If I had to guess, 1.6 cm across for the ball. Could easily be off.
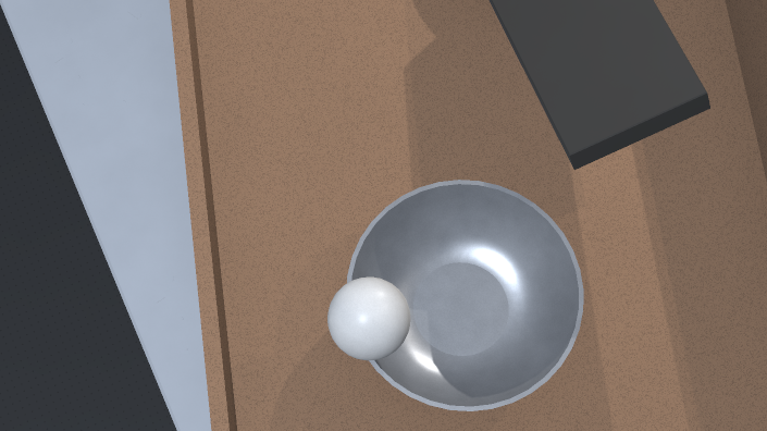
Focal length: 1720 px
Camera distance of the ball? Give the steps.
Real span ≈ 5.0 cm
Edge pixels: (328, 318), (409, 318)
Span in the image = 409 - 328 = 81 px
Distance = focal length · real span / span in the image = 1720 · 5.0 / 81 = 106.2 cm
